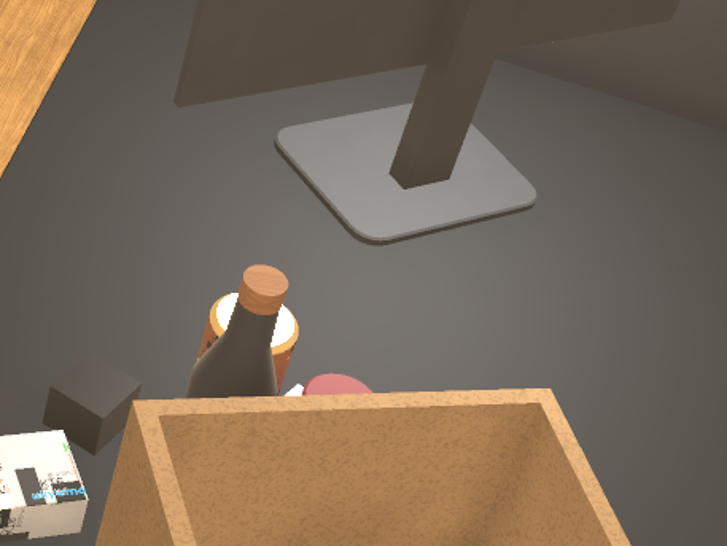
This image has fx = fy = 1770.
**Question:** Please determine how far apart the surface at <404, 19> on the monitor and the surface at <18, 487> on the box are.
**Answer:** 0.55m

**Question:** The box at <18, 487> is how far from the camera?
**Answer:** 1.21m

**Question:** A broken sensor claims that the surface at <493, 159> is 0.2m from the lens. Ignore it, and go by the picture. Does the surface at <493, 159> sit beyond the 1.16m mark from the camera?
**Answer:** yes

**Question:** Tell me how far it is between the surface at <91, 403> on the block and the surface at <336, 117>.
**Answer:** 0.53m

